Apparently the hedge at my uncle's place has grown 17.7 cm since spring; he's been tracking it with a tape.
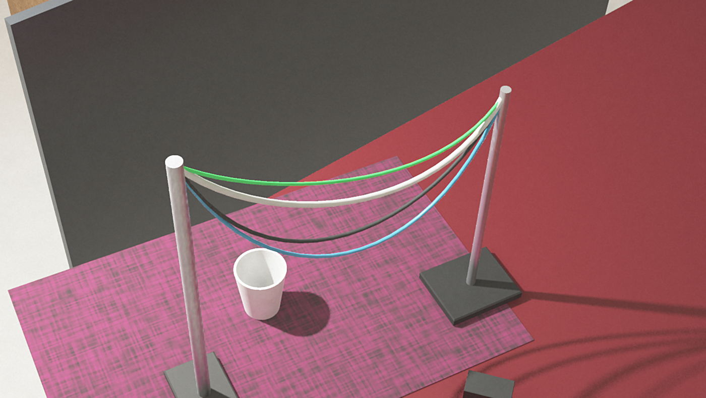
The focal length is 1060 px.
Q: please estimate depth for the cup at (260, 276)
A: Its depth is about 153.3 cm.
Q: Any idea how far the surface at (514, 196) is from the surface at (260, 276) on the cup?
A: Roughly 44.4 cm in a straight line.
